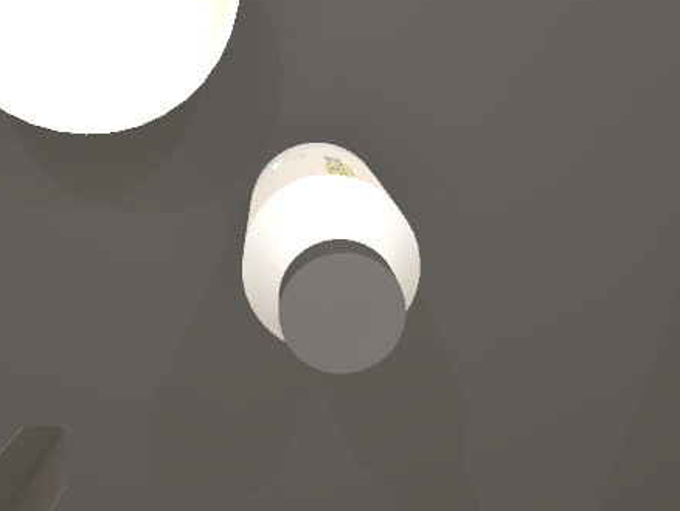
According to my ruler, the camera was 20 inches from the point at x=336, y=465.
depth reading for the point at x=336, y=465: 20 inches
